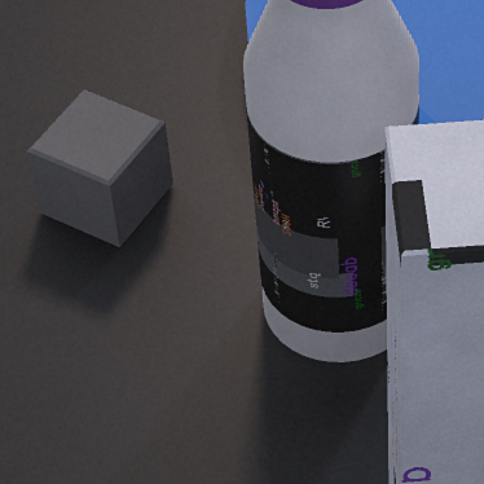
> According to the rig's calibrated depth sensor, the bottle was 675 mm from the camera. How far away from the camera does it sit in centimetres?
The distance from the camera to the bottle is 67.5 centimeters.
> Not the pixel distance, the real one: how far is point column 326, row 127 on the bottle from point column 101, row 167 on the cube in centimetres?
The 3D distance between point column 326, row 127 on the bottle and point column 101, row 167 on the cube comes to 14.7 centimeters.
